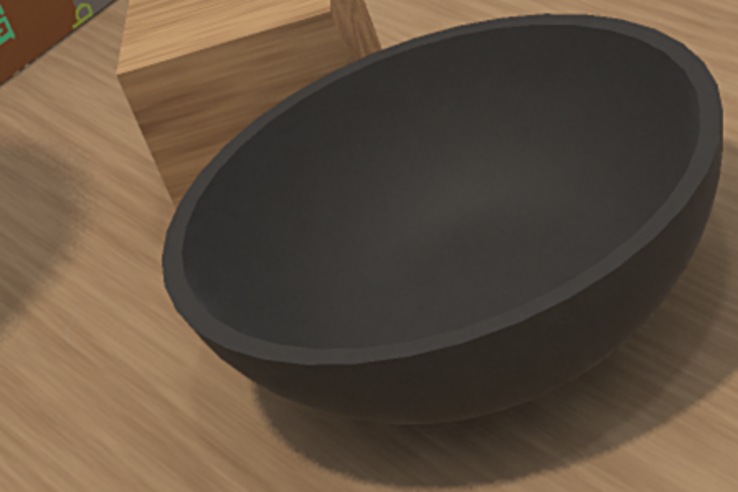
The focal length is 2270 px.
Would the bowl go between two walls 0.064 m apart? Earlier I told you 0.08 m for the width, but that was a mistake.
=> no
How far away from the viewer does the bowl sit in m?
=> 0.344 m
